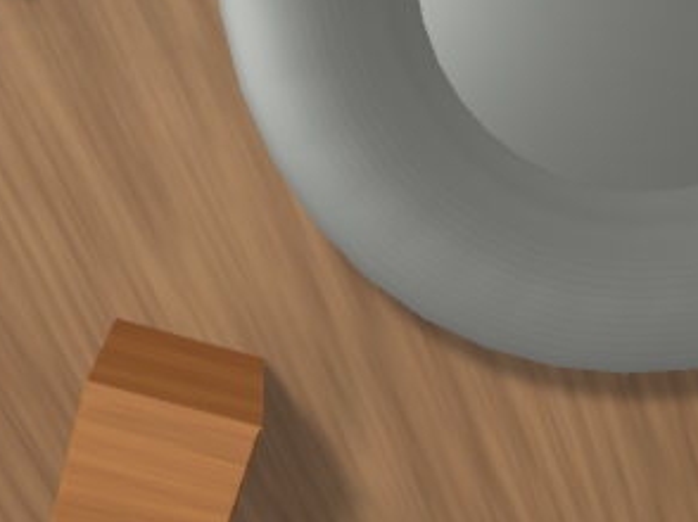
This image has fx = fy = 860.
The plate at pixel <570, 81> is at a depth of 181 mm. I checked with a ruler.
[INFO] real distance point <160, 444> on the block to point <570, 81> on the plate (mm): 109
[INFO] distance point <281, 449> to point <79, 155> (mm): 83
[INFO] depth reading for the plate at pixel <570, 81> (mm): 181
